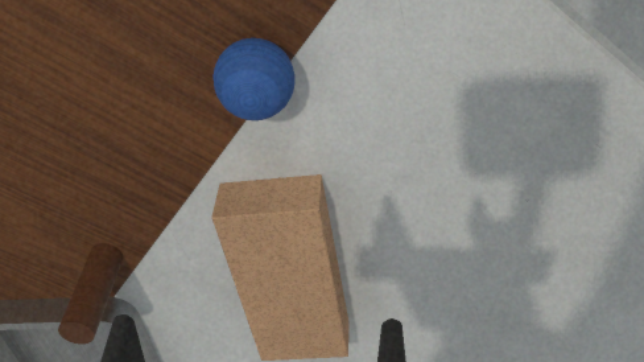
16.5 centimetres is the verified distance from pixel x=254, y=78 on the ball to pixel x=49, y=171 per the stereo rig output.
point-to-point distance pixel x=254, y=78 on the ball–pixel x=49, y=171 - 16.5 centimetres
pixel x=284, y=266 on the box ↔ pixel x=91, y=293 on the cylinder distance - 12 centimetres
